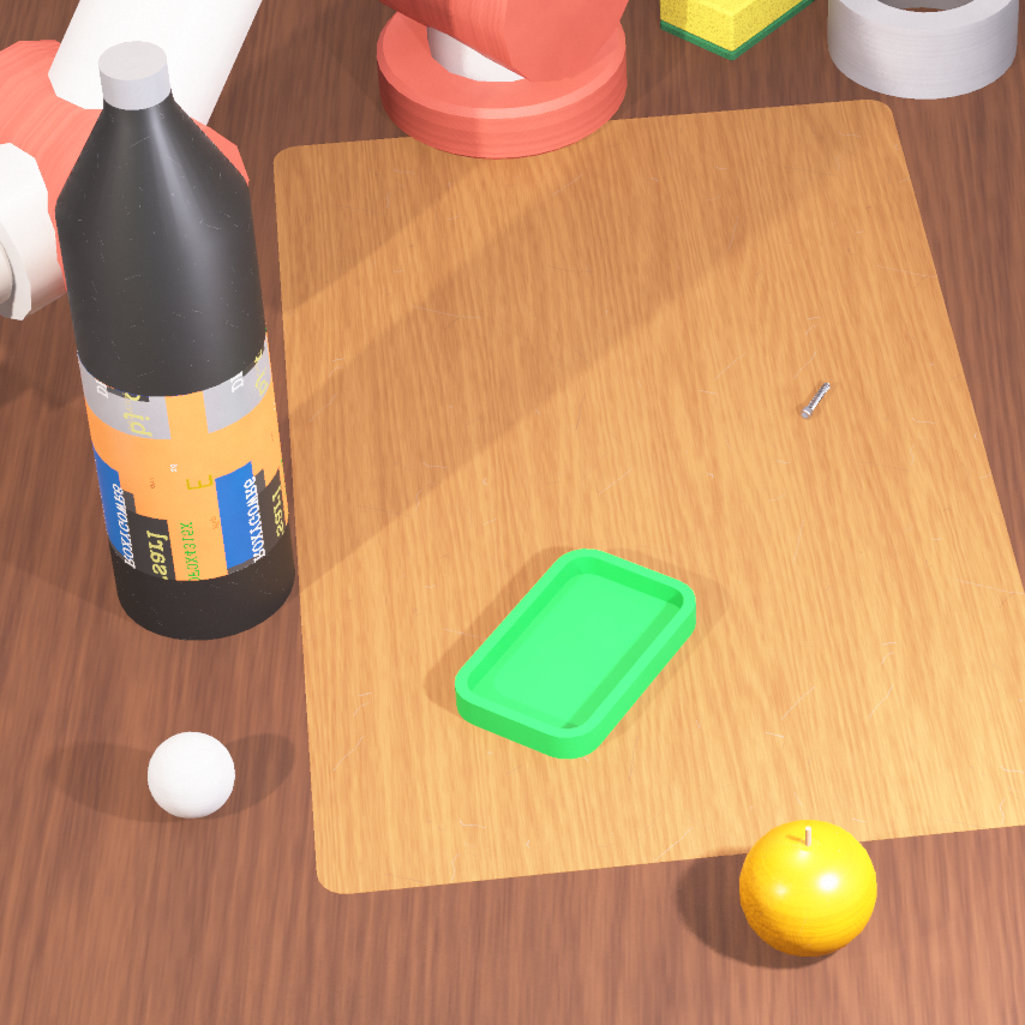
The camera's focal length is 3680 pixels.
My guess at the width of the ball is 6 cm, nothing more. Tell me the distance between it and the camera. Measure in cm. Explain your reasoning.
Physical span ≈ 3.9 cm
Endpoints: (148, 775), (234, 775)
Apparent span = 234 − 148 = 86 px
Distance = focal length × physical span / apparent span = 3680 × 3.9 / 86 = 166.9 cm
